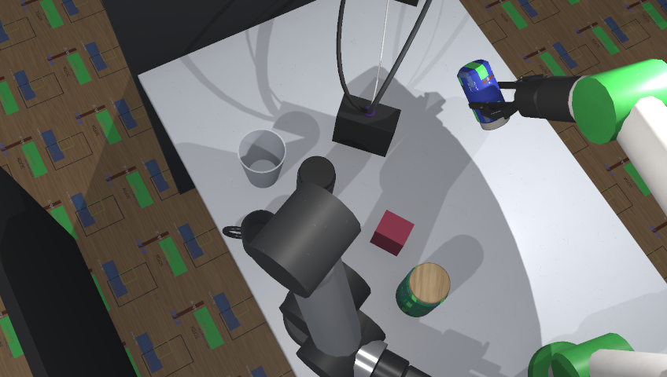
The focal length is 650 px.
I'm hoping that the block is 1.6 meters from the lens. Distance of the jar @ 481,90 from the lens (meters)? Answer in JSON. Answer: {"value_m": 1.16}
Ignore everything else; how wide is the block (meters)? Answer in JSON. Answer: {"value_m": 0.06}
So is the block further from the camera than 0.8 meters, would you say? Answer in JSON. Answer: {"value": true}
